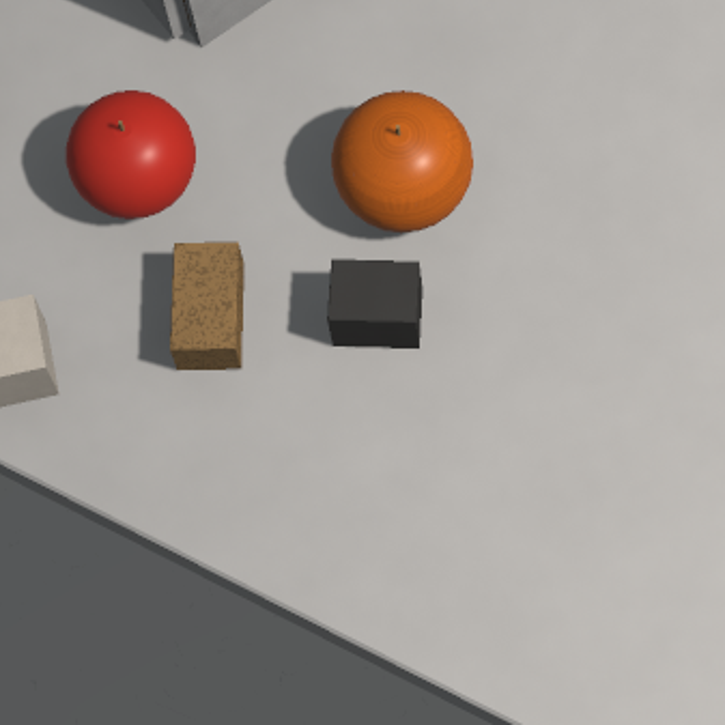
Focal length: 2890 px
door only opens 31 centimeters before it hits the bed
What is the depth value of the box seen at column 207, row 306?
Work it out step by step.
Actual size: about 7.2 cm
Edge pixels: (205, 369), (208, 244)
Apparent size = sqrt((208 - 205)^2 + (369 - 244)^2) = 125 px
Distance = focal length * actual size / apparent size = 2890 * 7.2 / 125 = 166.5 cm
